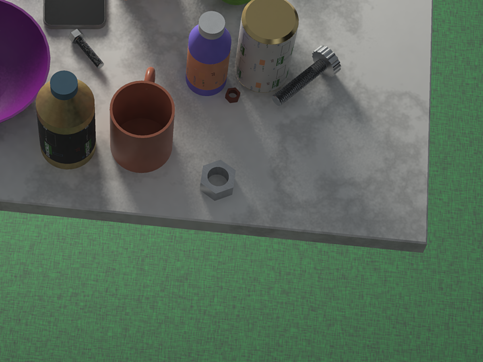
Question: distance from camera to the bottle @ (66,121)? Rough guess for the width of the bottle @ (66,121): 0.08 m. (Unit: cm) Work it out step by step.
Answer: Actual size: about 6.4 cm
Endpoints: (37, 120), (95, 118)
Size in the image = sqrt((95 - 37)^2 + (120 - 118)^2) = 58 px
Focal length: about 1480 px
Depth = focal length * actual size / size in the image = 1480 * 6.4 / 58 = 163.3 cm
